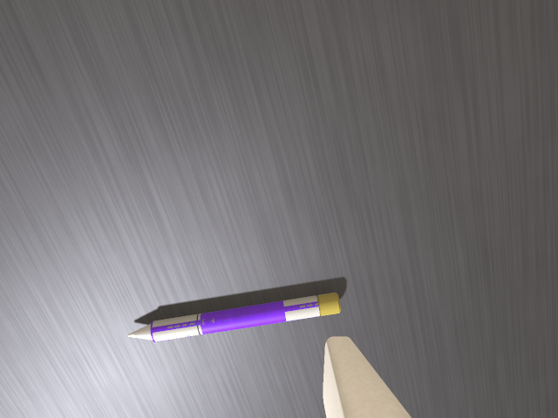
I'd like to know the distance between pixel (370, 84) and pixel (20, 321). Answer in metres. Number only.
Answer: 0.215
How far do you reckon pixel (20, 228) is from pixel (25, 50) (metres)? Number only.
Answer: 0.083
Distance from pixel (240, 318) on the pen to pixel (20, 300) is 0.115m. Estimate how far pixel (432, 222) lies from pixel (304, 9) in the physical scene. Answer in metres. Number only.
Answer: 0.119
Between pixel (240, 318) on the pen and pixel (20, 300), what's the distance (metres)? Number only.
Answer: 0.115
